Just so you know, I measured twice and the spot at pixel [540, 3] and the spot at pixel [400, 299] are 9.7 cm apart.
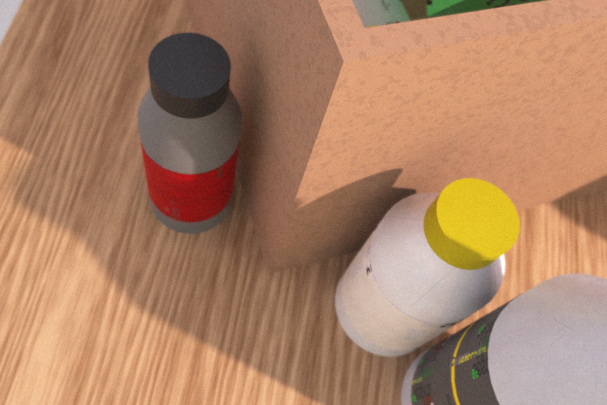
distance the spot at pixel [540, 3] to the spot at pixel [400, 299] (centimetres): 9.7
